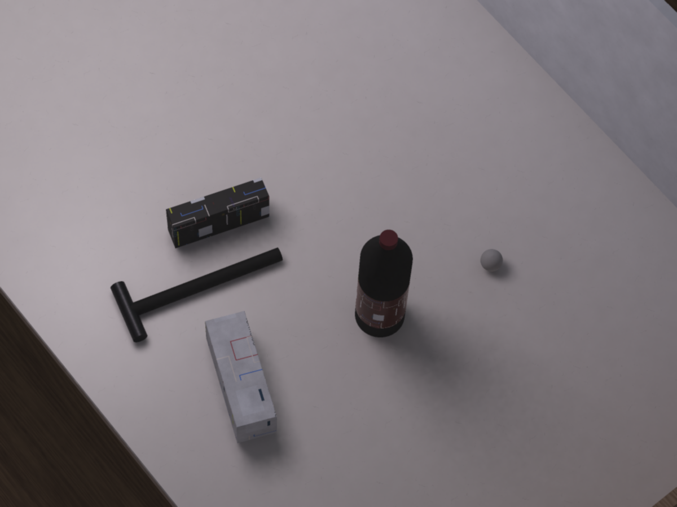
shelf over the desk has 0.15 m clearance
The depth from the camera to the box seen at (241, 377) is 3.59 m.
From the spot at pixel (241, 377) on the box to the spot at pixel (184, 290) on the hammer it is 0.22 m.
